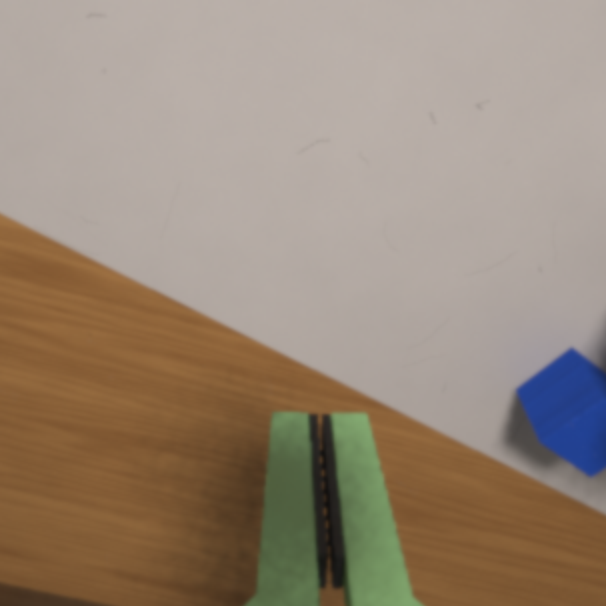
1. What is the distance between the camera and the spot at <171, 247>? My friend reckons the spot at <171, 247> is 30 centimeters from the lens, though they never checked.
27.1 centimeters
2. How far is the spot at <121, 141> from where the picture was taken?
24.1 centimeters
